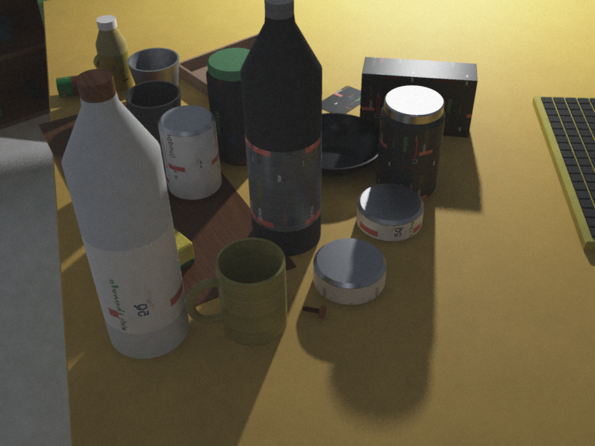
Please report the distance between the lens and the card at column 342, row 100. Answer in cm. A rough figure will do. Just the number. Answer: 117
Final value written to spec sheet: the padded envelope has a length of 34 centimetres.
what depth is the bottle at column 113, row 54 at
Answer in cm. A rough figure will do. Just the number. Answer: 113
